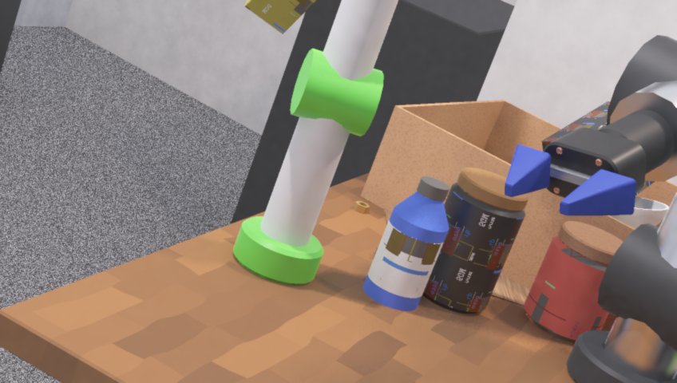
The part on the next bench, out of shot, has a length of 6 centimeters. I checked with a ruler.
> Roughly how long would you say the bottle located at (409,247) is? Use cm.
13 cm
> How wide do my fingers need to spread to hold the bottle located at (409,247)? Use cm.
6 cm
